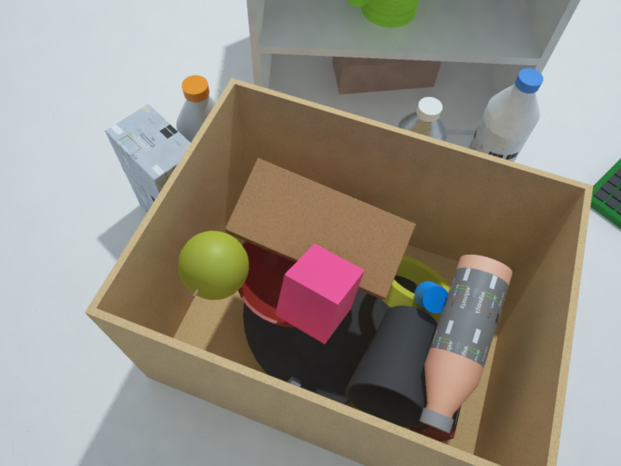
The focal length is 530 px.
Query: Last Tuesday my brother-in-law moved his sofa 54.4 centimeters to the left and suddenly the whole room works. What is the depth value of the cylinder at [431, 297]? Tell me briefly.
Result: 56.8 centimeters, roughly.
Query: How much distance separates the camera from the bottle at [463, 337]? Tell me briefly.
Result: The camera is 50.7 centimeters from the bottle at [463, 337].
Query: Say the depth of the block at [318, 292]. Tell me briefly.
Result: It's roughly 46.4 centimeters from the lens.
